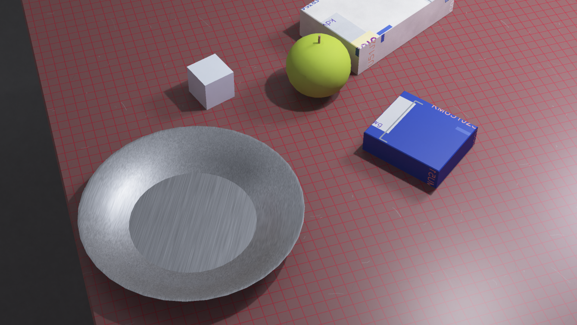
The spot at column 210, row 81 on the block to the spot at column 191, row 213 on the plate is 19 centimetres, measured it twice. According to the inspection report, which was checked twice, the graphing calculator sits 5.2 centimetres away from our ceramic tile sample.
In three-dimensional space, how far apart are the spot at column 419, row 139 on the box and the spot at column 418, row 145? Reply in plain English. 1 centimetre
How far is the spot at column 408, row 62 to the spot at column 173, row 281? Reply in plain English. 47.3 centimetres
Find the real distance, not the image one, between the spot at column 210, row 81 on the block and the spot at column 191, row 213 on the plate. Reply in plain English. You said it's 19 centimetres.
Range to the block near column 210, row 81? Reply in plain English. The depth is 130.7 centimetres.
